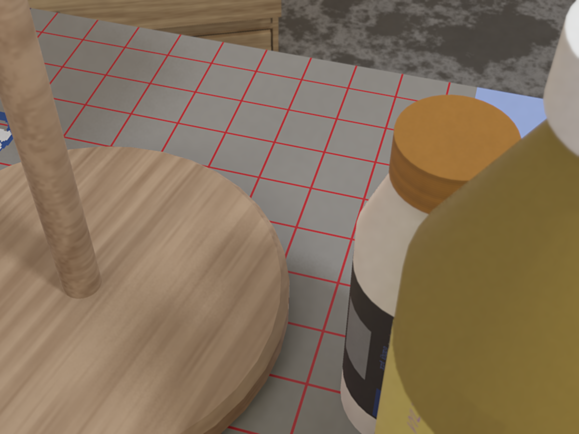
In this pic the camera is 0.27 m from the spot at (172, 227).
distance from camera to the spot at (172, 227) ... 0.27 m
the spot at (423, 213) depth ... 0.171 m
